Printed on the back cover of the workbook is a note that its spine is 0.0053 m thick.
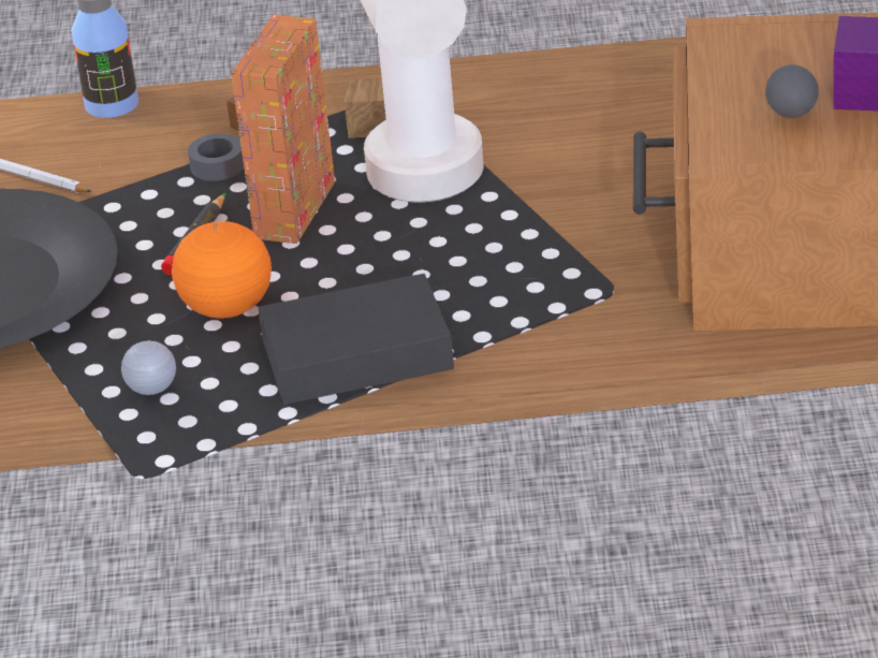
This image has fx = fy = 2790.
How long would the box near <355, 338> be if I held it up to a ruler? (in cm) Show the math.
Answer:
Depth ≈ 221.8 cm
Opposite edges: (268, 356), (443, 319)
Size in pixels = √((443 - 268)² + (356 - 319)²) = 179 px
Physical size = depth · size in pixels / focal length = 221.8 · 179 / 2790 = 14.2 cm
